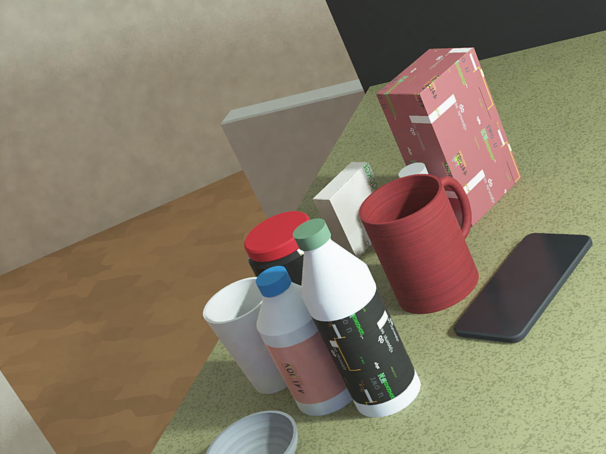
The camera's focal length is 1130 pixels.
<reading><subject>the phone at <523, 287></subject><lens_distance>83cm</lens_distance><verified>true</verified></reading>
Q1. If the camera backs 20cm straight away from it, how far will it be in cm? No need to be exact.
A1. 103cm

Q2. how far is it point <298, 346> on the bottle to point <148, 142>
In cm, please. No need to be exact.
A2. About 212cm

